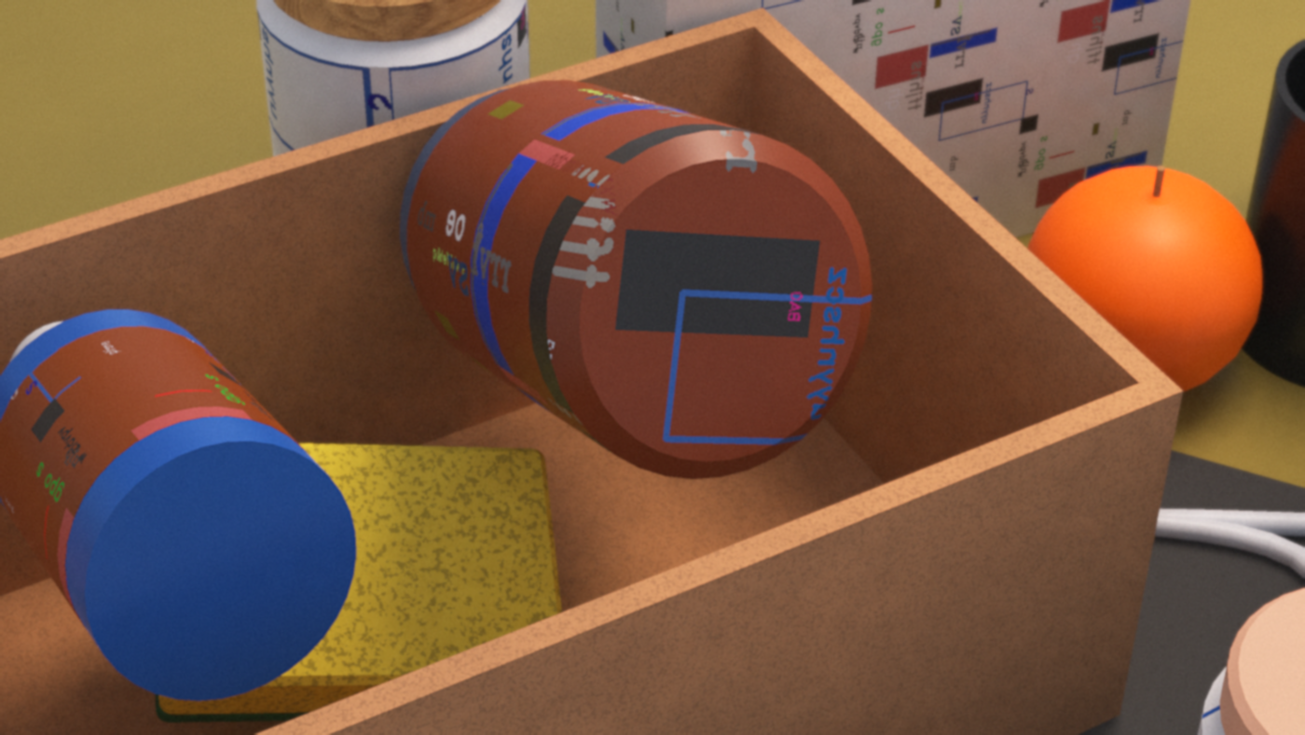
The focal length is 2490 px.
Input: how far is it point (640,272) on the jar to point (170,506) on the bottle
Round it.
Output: 12 cm
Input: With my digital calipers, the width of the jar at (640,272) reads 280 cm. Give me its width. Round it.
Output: That 280 cm doesn't fit this picture. I'd estimate 8 cm.
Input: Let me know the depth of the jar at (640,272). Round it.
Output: 59 cm
